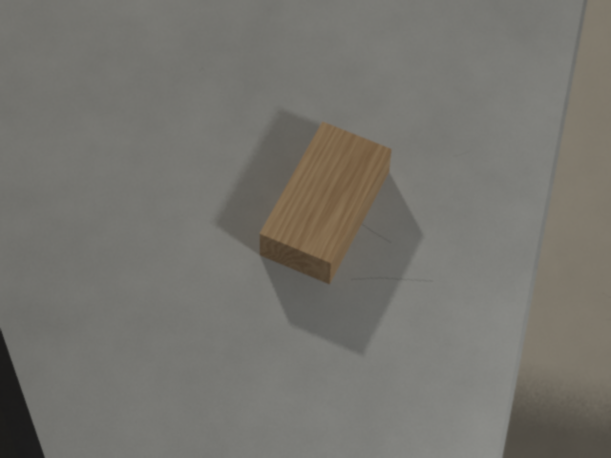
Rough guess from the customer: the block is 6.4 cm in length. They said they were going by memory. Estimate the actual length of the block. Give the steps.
Distance from the camera: about 83.3 cm
Endpoints: (290, 267), (359, 137)
Size in pixels = sqrt((359 - 290)^2 + (267 - 137)^2) = 147 px
Focal length: about 1850 px
Actual size = distance from the camera * size in pixels / focal length = 83.3 * 147 / 1850 = 6.6 cm
